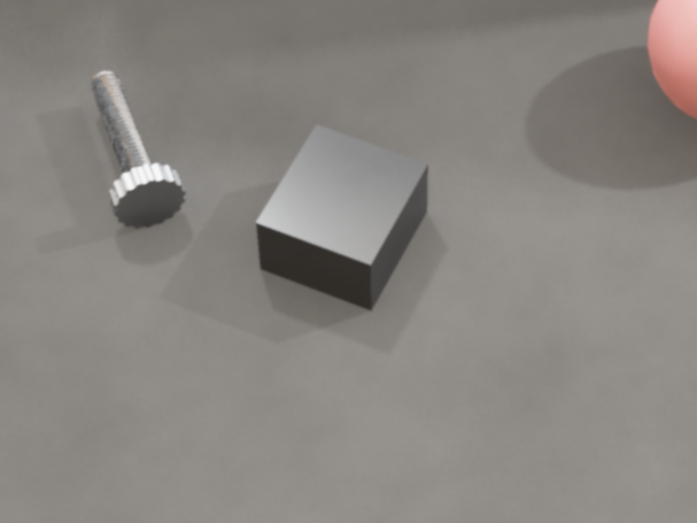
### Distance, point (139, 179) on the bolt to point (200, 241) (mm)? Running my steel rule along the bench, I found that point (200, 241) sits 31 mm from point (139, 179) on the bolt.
31 mm.

